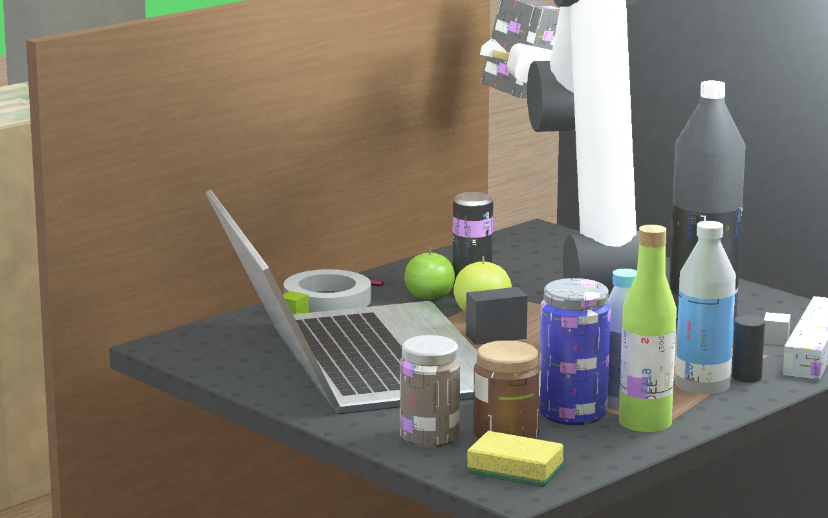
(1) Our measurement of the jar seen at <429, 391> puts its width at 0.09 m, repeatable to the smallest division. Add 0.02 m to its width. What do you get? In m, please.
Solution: 0.11 m
